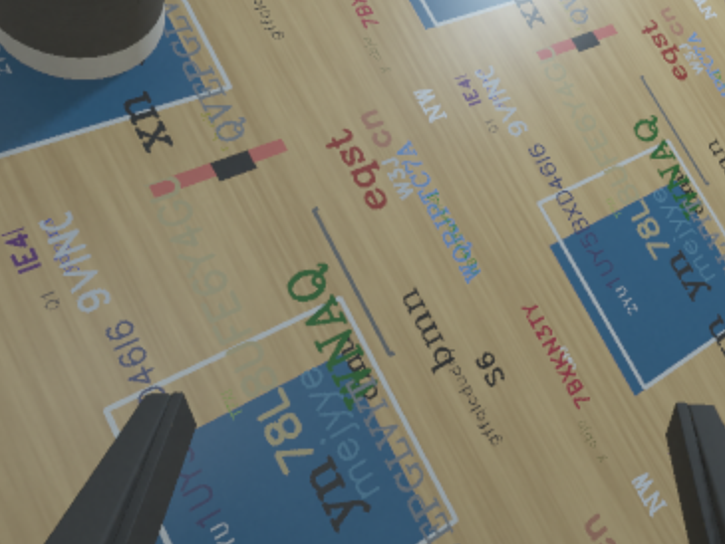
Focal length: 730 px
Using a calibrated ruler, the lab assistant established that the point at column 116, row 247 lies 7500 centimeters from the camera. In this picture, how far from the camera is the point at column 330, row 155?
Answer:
approximately 29.5 centimeters
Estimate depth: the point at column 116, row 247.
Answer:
That 7500 centimeters doesn't fit this picture. I'd estimate 26.6 centimeters.
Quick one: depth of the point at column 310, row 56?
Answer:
approximately 30.6 centimeters
